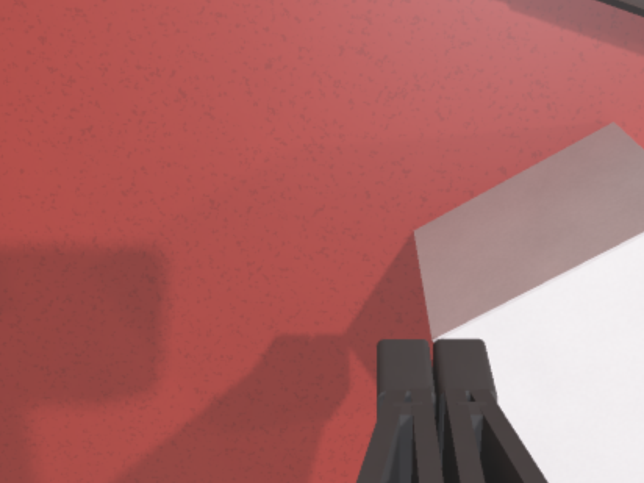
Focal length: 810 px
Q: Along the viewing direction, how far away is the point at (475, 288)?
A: 6.4 in.
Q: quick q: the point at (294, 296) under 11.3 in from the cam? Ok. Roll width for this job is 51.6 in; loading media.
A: Yes.
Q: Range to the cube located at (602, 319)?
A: 6 in.
